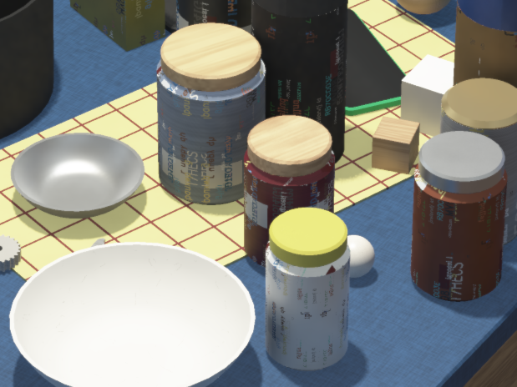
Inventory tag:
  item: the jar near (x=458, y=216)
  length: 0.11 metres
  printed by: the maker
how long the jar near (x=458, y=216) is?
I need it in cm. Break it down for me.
Actual size = 11.0 cm (given)
No estimate is needed, so the answer is 11.0 cm.
